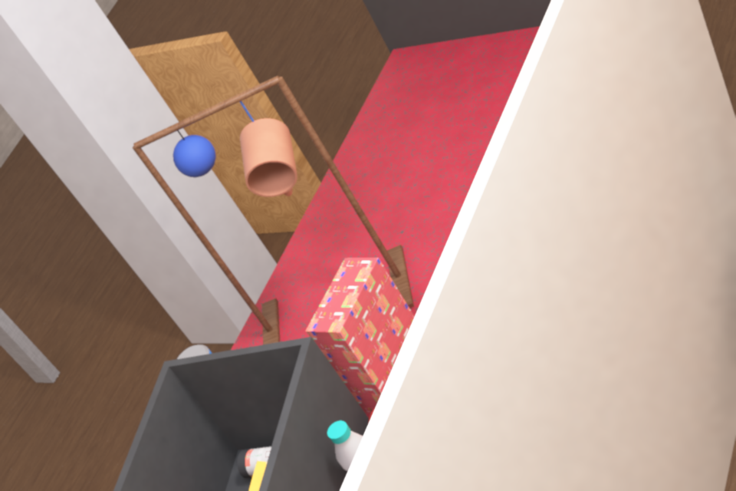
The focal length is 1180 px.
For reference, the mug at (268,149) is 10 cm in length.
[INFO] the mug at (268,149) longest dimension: 10 cm
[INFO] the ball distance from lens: 153 cm
